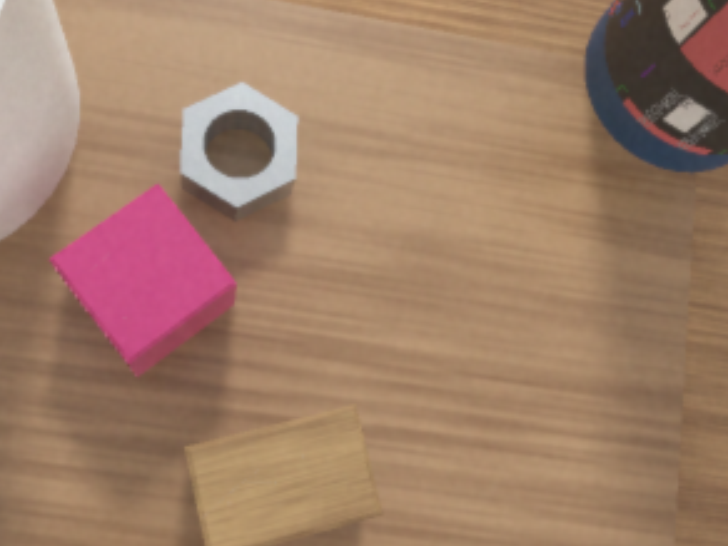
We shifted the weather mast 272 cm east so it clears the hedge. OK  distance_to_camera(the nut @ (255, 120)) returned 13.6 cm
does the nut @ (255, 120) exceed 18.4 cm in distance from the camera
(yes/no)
No
